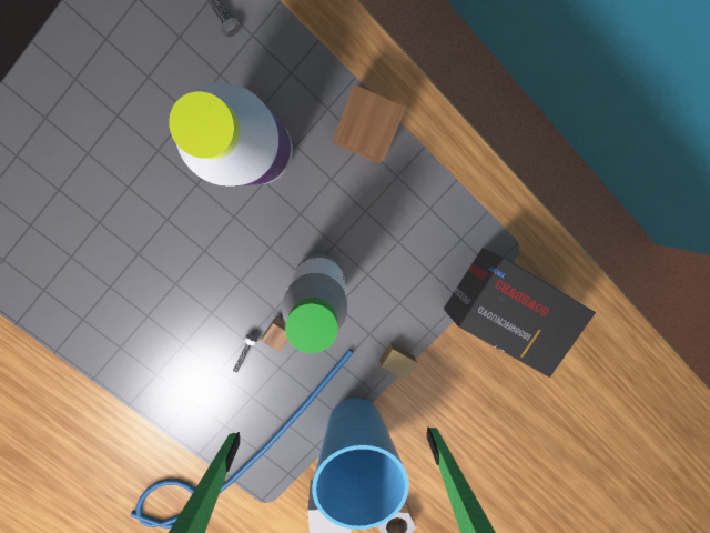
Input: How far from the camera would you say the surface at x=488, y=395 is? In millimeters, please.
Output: About 385 millimetres
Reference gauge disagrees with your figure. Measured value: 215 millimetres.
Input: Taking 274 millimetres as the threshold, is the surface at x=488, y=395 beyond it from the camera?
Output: No
